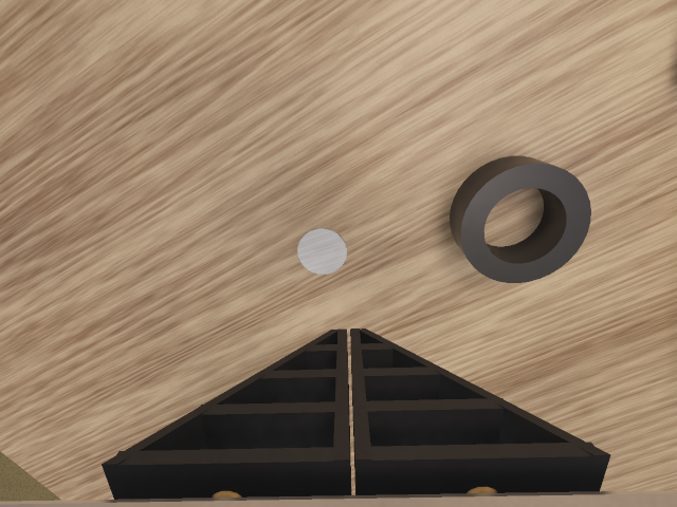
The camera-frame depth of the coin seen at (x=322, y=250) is 17.5cm.
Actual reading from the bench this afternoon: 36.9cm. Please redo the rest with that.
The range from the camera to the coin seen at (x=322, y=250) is 36.9cm.
